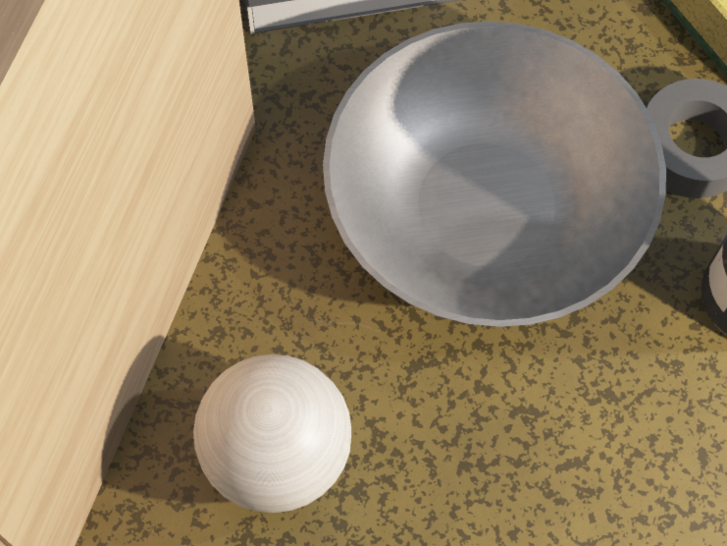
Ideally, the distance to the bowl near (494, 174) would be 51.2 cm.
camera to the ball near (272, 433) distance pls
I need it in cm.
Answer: 55.5
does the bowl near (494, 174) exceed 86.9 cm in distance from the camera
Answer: no
